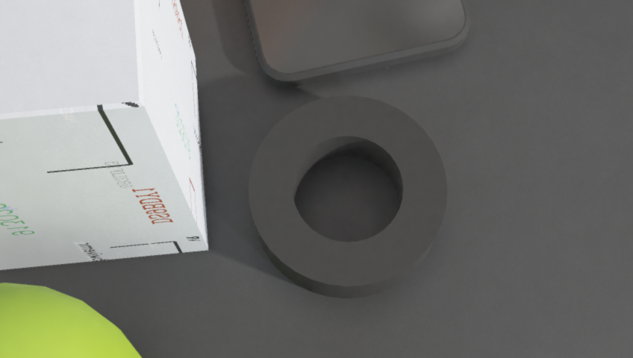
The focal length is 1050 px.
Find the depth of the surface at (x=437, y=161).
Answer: In camera coordinates, the surface at (x=437, y=161) has a depth of 12 inches.
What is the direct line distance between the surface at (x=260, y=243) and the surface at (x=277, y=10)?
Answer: Straight-line distance, the surface at (x=260, y=243) to the surface at (x=277, y=10): 2.9 inches.
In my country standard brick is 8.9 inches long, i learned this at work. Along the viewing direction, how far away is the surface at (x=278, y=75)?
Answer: The depth of the surface at (x=278, y=75) is 12.8 inches.
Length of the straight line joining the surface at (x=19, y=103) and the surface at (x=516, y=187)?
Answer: The surface at (x=19, y=103) and the surface at (x=516, y=187) are 6.8 inches apart.
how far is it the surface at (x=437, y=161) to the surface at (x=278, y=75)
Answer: Measured point to point, the surface at (x=437, y=161) and the surface at (x=278, y=75) are 2.3 inches apart.
